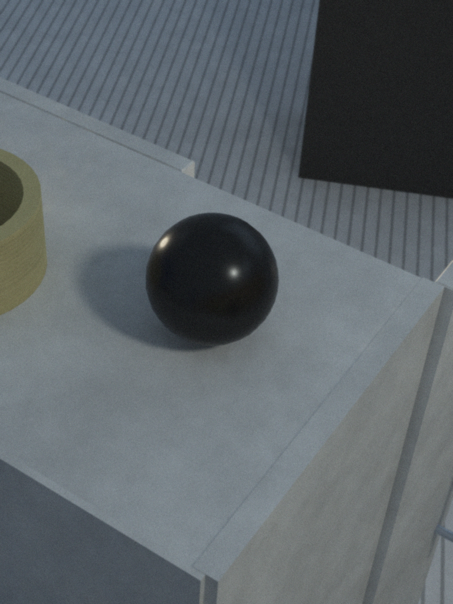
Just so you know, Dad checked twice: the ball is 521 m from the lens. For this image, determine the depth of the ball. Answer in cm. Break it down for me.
521 m can't be right, so I'll go by the picture.
Actual size ≈ 6.5 cm
Opposite edges: (145, 279), (278, 279)
Size in pixels = 278 - 145 = 133 px
Focal length ≈ 1060 px
Depth = focal length × actual size / size in pixels = 1060 × 6.5 / 133 = 51.8 cm
